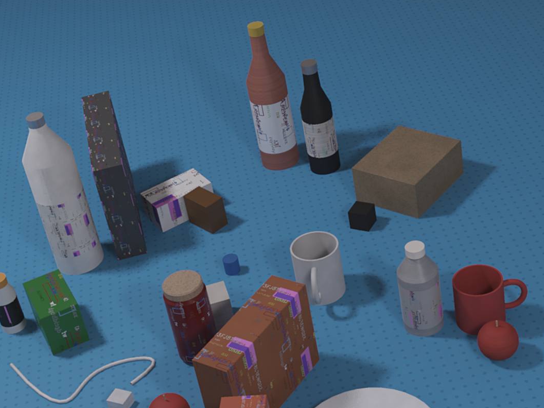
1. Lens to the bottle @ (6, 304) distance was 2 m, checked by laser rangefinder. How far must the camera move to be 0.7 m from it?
Going by the figure you gave, it's 1.3 m.
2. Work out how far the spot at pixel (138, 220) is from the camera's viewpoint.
2.13 m from the camera.
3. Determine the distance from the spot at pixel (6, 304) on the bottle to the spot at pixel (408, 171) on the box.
I get 0.75 m.
